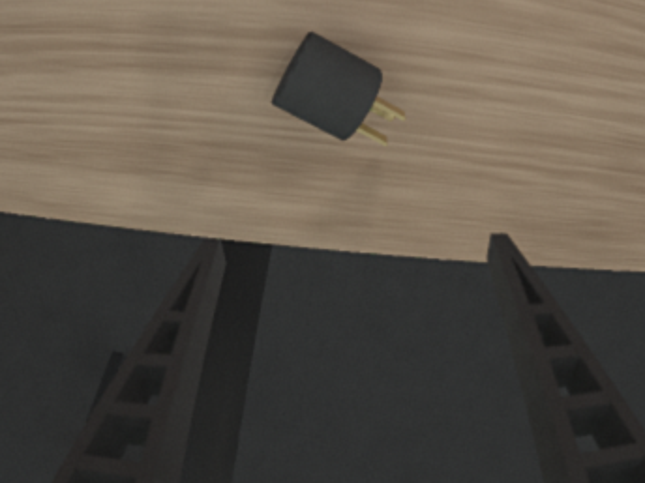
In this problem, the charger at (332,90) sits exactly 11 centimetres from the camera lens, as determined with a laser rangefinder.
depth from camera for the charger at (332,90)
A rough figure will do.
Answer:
11 centimetres
